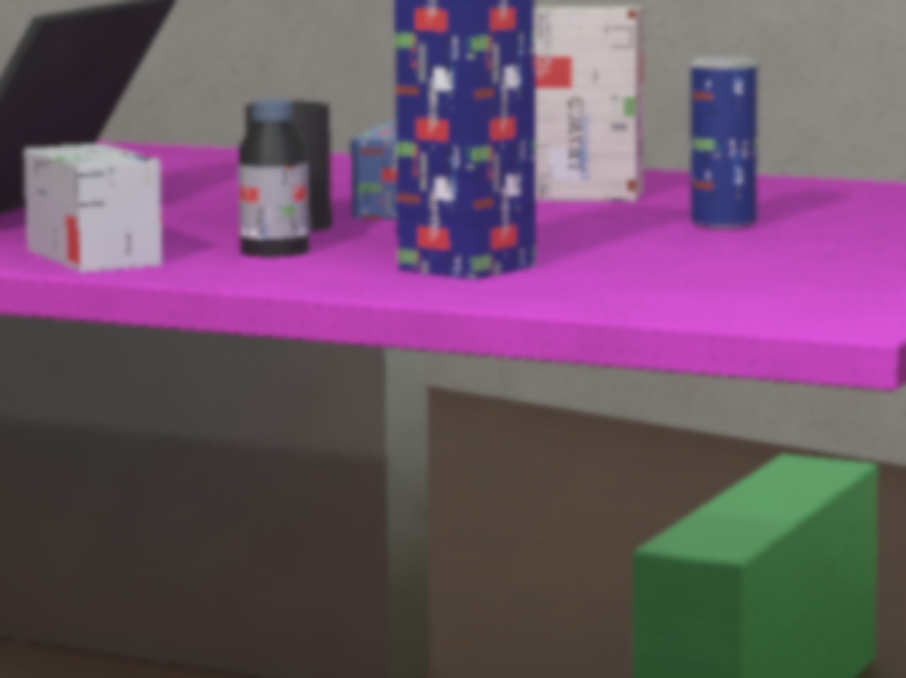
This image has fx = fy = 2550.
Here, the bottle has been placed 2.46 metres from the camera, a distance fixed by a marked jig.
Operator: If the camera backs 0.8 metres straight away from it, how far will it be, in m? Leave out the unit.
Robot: 3.26
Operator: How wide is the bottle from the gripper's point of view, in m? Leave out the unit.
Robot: 0.06
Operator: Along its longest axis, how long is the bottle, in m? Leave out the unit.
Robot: 0.15
